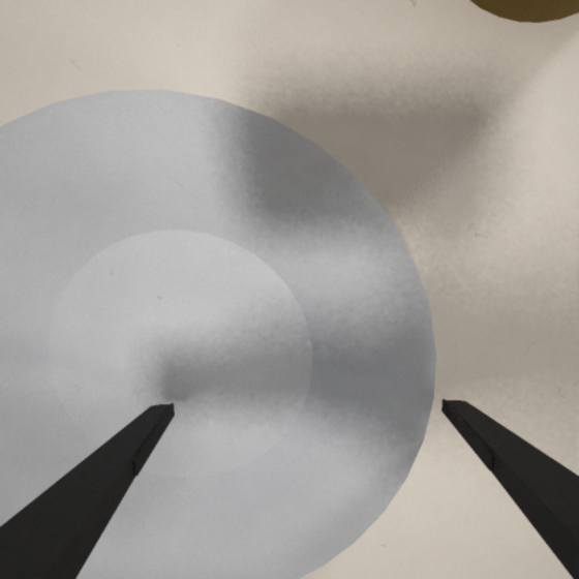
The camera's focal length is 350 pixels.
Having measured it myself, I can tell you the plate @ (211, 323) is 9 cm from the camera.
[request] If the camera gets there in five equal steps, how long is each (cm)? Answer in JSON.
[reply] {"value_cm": 1.8}
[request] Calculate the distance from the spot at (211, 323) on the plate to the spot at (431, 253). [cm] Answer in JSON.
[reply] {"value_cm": 6}
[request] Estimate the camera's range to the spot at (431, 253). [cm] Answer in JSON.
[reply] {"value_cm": 9.1}
